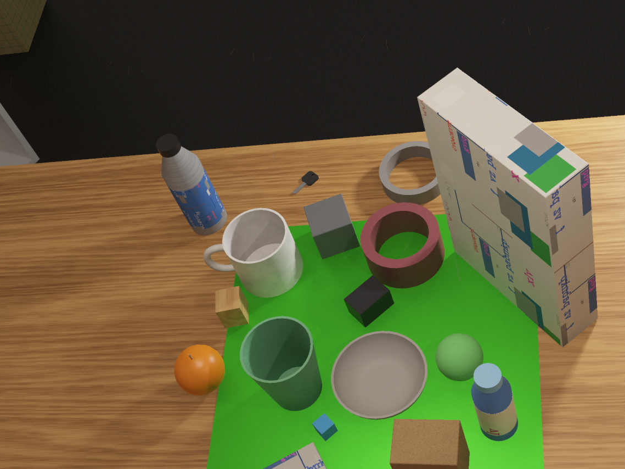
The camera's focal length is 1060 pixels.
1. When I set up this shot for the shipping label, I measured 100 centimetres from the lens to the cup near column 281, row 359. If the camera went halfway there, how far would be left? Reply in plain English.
That comes to 50 centimetres.
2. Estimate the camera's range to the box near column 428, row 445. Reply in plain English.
The depth of the box near column 428, row 445 is 86.4 centimetres.
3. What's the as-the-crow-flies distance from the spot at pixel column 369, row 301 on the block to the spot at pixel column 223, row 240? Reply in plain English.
The straight-line distance between the spot at pixel column 369, row 301 on the block and the spot at pixel column 223, row 240 is 15.8 centimetres.
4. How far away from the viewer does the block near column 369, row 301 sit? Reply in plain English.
Along the camera's viewing axis, the block near column 369, row 301 is 100.9 centimetres out.
